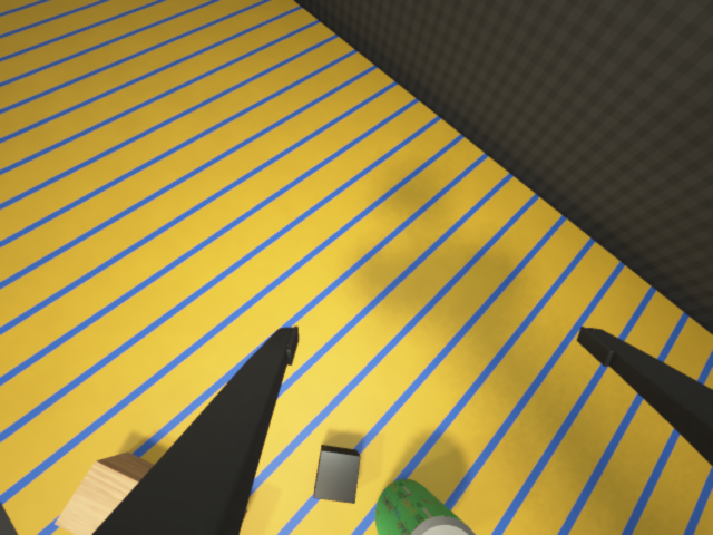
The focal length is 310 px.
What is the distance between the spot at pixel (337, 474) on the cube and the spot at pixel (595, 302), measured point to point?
16.3in.
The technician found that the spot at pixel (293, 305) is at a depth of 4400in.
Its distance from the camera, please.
Roughly 15.9in. The 4400in figure must have the wrong number or unit.
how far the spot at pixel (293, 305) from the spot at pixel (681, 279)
21.7in.
